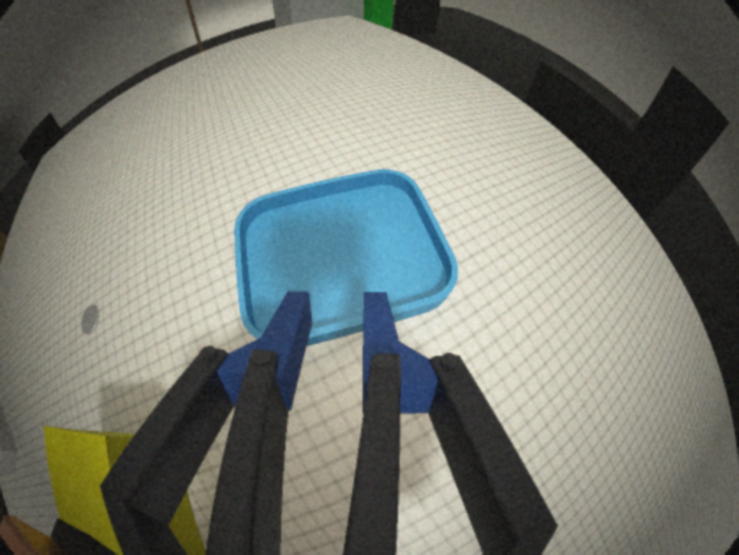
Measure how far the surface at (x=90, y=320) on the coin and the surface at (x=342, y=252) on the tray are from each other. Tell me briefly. Somewhere around 183 millimetres.
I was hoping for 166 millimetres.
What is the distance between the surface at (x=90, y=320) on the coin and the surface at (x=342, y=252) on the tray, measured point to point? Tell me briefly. ~183 millimetres
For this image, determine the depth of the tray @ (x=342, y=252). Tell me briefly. Roughly 145 millimetres.
